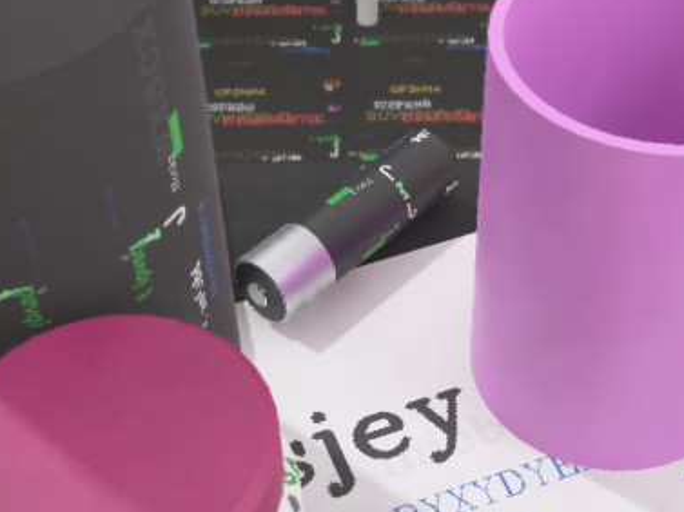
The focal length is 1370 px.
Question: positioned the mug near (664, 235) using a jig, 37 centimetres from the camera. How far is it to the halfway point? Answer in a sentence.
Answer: Going by the figure you gave, it's 18.5 centimetres.

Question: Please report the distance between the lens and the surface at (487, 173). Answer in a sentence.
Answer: It's 40.8 centimetres away.

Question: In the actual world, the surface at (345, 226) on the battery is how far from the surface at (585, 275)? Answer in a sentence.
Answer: It comes to 13 centimetres.

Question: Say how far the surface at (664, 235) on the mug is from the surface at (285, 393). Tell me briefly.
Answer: 16.2 centimetres

